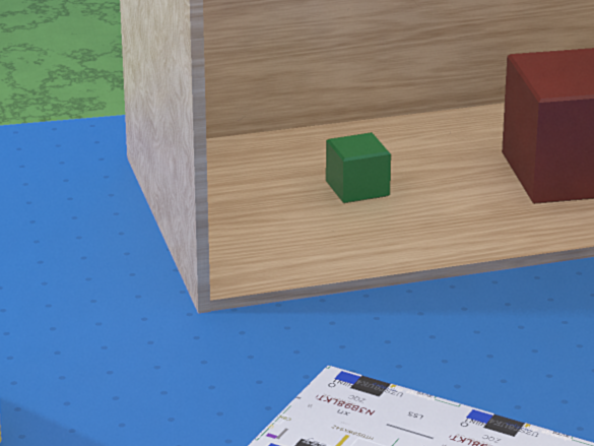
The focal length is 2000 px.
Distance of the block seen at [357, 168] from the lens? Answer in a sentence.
The range from the camera to the block seen at [357, 168] is 1038 millimetres.
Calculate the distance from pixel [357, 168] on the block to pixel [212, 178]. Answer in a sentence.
The straight-line distance between pixel [357, 168] on the block and pixel [212, 178] is 84 millimetres.
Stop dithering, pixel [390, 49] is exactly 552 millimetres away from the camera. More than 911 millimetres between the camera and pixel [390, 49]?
No
